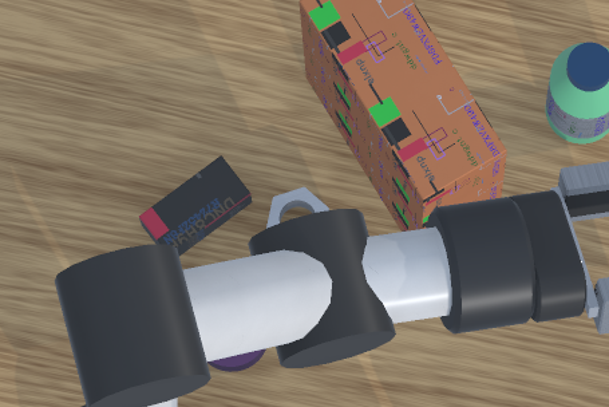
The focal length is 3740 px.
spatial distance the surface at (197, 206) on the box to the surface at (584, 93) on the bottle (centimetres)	27
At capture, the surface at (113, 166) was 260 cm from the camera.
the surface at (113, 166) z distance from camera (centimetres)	260
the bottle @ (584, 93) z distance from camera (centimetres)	250
